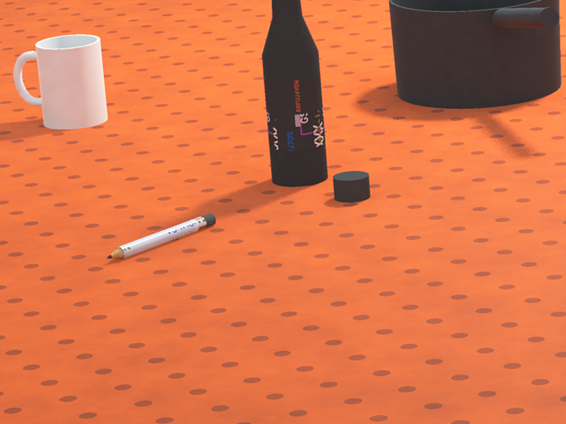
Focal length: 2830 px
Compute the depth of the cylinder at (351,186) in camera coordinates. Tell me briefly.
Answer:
Roughly 2.9 meters.
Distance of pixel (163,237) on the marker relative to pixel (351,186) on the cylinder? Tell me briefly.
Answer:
They're about 0.2 meters apart.
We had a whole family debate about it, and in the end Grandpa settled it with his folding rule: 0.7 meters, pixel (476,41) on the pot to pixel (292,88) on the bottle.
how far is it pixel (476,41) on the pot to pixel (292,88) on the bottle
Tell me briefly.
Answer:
Straight line: 0.7 meters.
